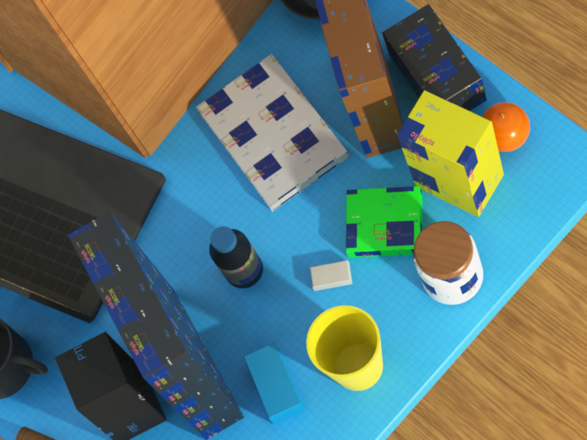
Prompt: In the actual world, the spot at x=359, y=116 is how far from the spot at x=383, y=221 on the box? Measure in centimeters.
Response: 14 cm

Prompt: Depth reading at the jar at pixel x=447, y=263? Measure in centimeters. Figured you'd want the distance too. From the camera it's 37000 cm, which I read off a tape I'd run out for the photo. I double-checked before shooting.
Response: Roughly 211 cm. The 37000 cm figure must have the wrong number or unit.

